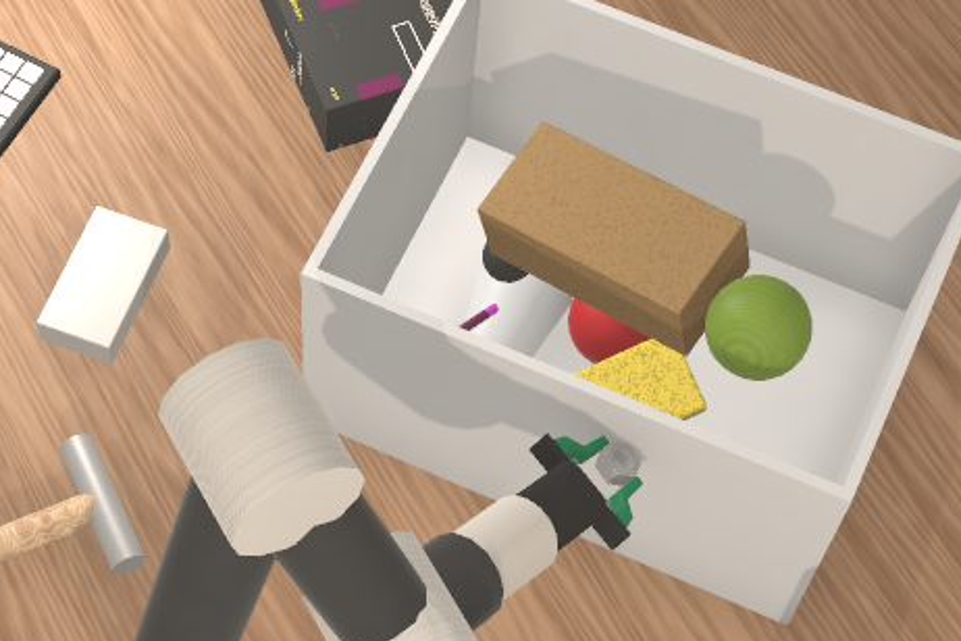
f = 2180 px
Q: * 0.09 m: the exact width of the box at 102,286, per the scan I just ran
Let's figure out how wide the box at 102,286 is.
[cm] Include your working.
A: Actual size ≈ 9.0 cm (your figure)
There's nothing to calculate: the width is 9.0 cm.
